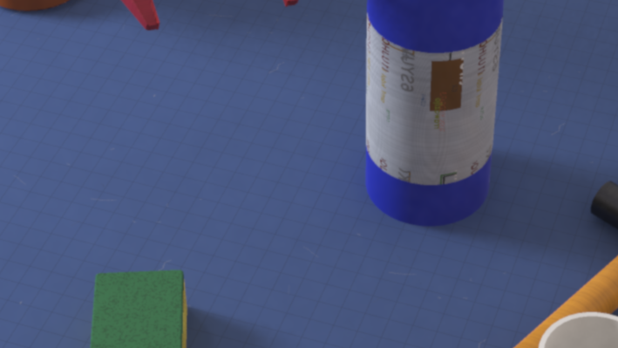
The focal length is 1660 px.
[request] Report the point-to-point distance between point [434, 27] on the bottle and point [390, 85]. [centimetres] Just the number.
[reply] 6.4
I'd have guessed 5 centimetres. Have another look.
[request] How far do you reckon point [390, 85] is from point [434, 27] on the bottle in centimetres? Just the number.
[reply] 6.4
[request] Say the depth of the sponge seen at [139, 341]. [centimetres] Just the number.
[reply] 103.3
